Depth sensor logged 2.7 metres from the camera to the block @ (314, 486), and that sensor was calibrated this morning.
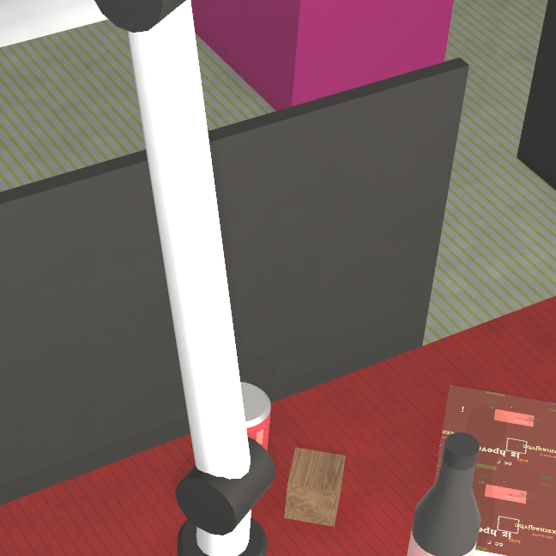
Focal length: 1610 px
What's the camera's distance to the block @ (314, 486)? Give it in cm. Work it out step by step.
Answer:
Depth ≈ 270.0 cm (given)
Answer: 270.0 cm
